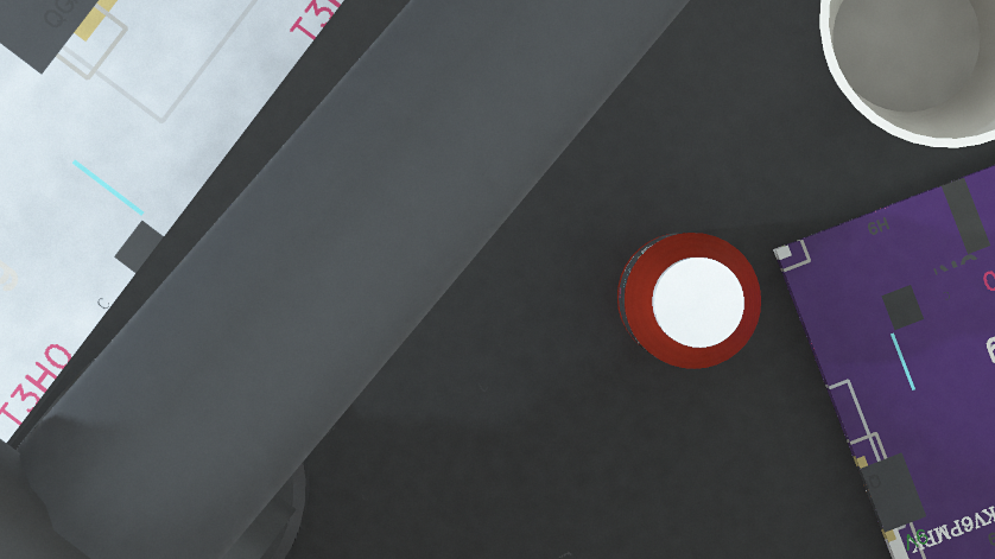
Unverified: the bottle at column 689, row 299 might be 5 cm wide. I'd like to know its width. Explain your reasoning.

Depth: about 110.5 cm
Endpoints: (618, 300), (760, 300)
Span in pixels = 760 - 618 = 142 px
Focal length: about 3230 px
Actual span = depth * span in pixels / focal length = 110.5 * 142 / 3230 = 4.9 cm
